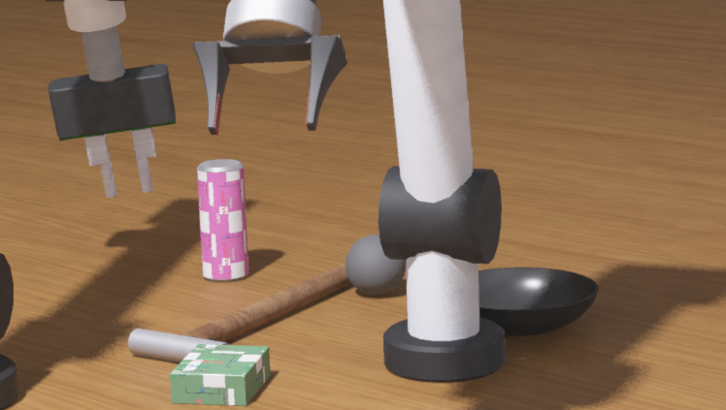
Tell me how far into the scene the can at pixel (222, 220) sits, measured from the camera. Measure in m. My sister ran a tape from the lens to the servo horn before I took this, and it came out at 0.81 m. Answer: 2.23 meters
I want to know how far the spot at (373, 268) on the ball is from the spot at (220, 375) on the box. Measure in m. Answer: 0.36 meters
